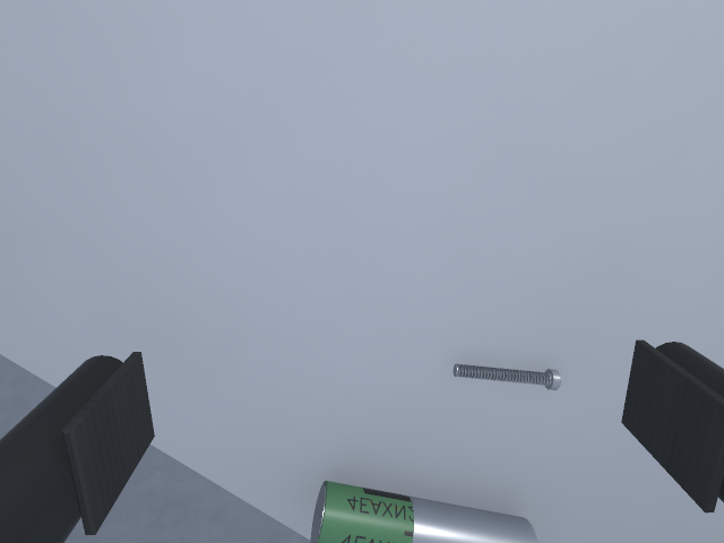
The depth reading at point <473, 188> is 13 cm.
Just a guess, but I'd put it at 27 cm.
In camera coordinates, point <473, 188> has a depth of 13 cm.
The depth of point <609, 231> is 13 cm.
